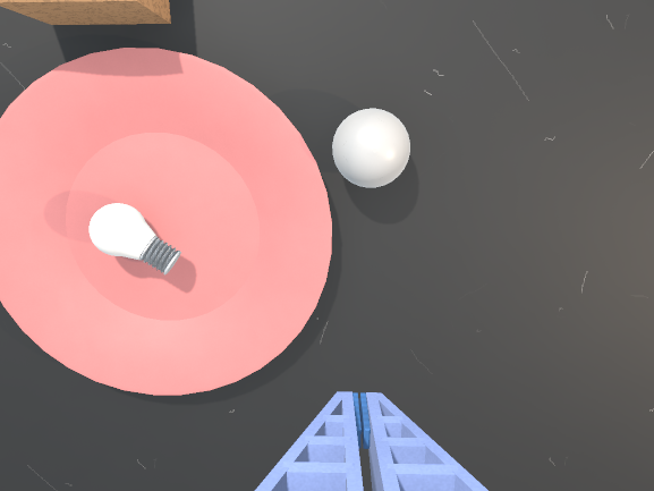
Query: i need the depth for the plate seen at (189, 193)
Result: Roughly 28.8 cm.
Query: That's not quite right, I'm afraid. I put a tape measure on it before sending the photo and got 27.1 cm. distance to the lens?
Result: Based on your figure, 27.1 cm.
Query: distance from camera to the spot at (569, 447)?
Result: 31.7 cm.
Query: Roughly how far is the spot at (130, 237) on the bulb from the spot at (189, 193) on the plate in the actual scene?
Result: Straight line: 4 cm.
